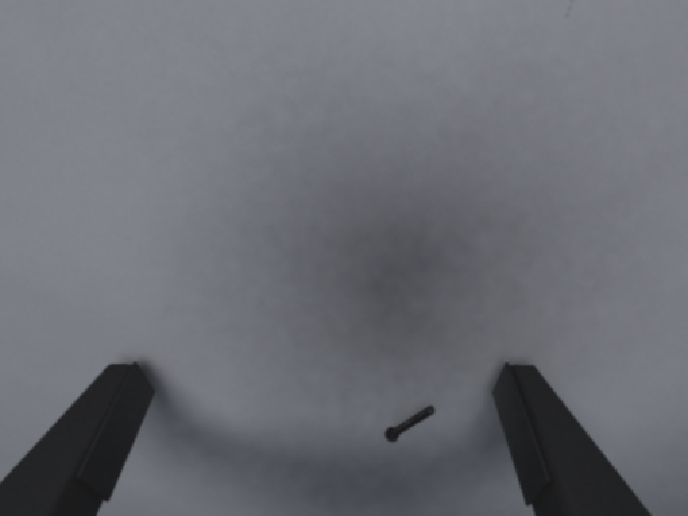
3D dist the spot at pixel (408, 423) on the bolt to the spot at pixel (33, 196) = 13 centimetres
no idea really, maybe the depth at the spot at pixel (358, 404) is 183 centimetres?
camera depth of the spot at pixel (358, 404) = 13 centimetres
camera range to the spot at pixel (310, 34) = 5 centimetres
